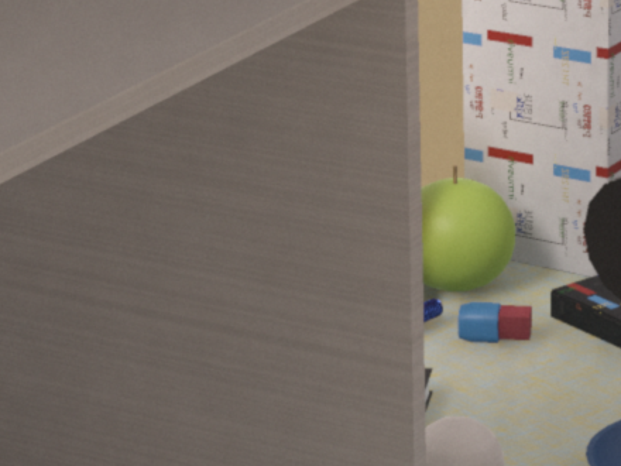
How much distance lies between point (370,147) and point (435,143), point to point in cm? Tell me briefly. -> A string stretched from point (370,147) to point (435,143) would measure 350.5 cm.
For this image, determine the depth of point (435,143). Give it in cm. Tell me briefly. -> The z-distance from the camera to point (435,143) is 461.9 cm.
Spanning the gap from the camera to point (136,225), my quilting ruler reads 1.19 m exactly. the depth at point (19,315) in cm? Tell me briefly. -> In camera coordinates, point (19,315) has a depth of 123.8 cm.
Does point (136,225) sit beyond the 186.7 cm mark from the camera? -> no
